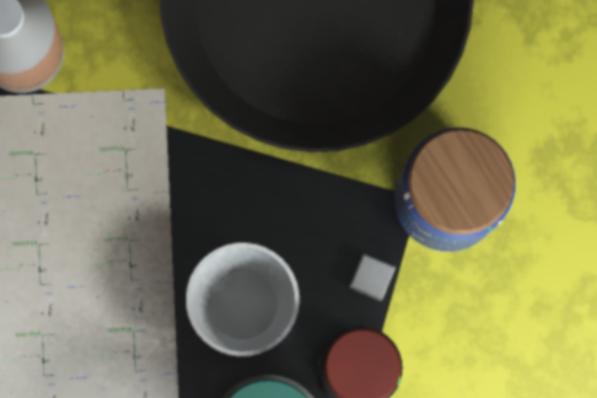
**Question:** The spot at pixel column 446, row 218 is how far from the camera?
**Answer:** 1.95 metres

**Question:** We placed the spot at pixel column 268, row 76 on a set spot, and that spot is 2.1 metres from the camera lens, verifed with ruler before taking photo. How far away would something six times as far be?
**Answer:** 12.6 metres

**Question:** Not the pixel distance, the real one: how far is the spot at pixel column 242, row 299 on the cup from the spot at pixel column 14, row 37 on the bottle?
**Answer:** 0.29 metres

